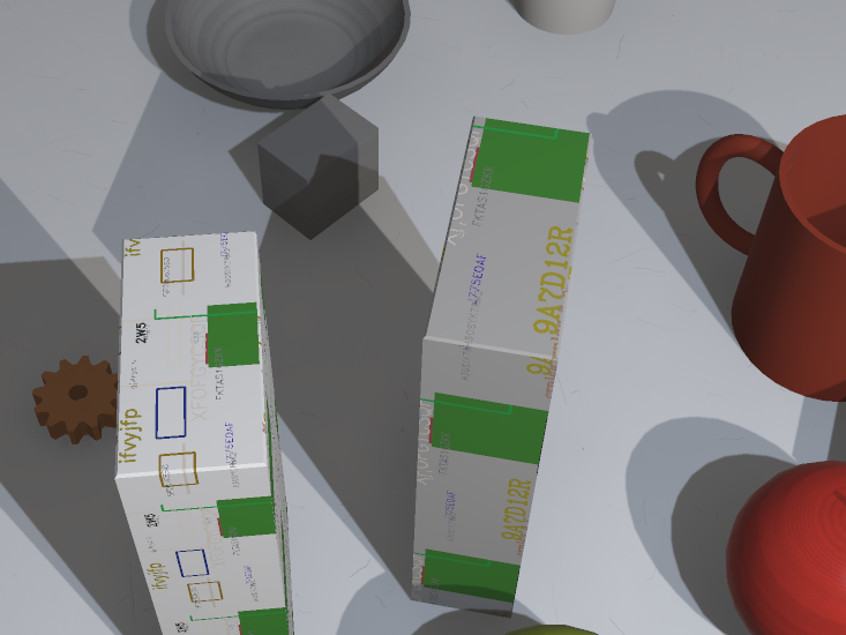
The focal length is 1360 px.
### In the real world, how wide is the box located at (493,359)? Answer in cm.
Probably around 3.9 centimetres.

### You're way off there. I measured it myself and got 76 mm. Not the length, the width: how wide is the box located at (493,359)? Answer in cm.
7.6 centimetres

